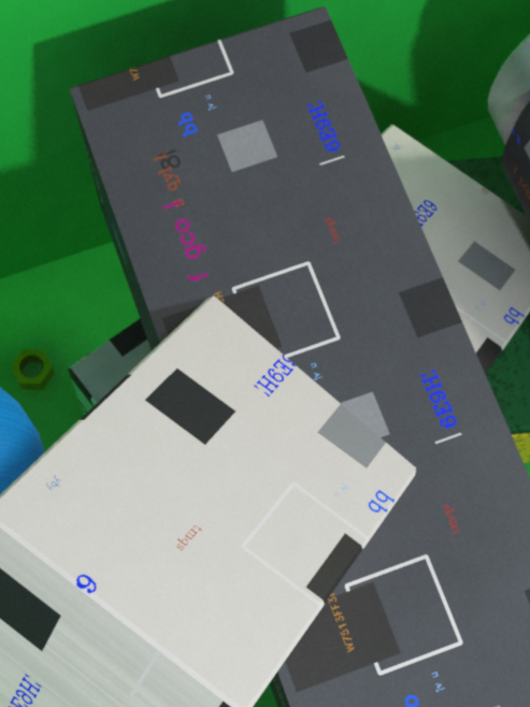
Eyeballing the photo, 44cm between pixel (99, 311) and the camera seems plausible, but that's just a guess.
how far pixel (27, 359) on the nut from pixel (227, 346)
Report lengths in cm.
About 18.4 centimeters apart.
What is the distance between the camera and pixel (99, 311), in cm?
53.8 centimeters, roughly.
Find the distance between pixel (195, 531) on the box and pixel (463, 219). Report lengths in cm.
Roughly 15.5 centimeters.
